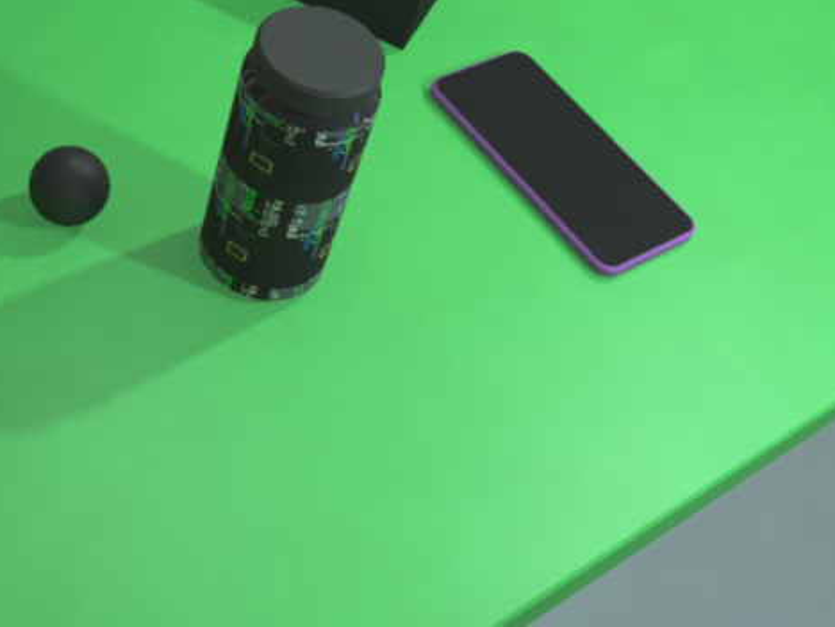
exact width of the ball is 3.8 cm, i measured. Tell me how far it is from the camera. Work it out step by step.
Physical size ≈ 3.8 cm (as stated)
Endpoints: (29, 185), (109, 185)
Size in pixels = 109 − 29 = 80 px
Focal length ≈ 1580 px
Distance = focal length × physical size / size in pixels = 1580 × 3.8 / 80 = 75.0 cm
